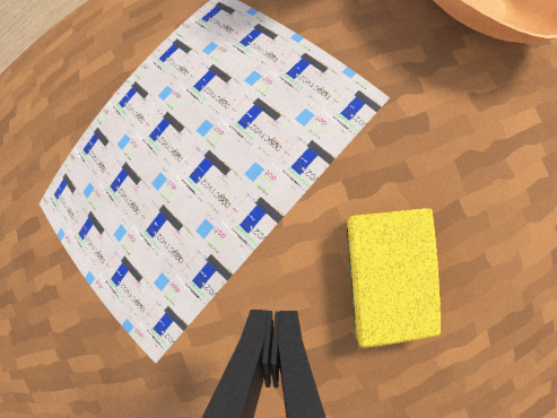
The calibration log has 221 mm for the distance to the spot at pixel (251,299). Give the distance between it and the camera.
According to the information above, 221 mm.
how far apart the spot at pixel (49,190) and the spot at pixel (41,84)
I get 154 mm.
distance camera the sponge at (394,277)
184 mm.
